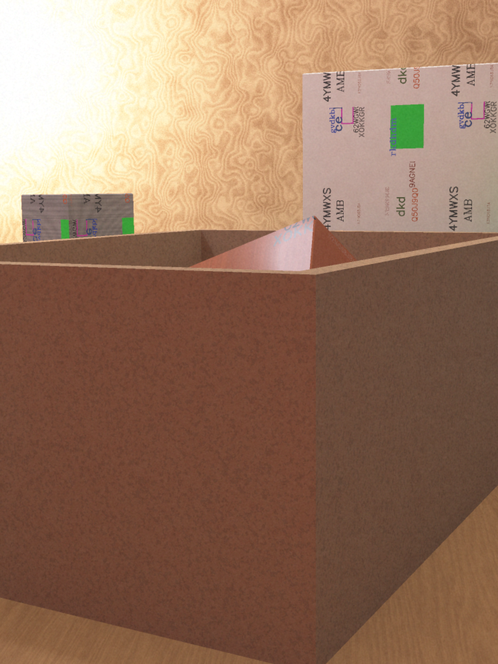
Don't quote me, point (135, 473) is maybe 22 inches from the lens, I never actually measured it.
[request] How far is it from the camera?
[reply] Around 17.8 inches
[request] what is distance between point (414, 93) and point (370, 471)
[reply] Around 19.2 inches
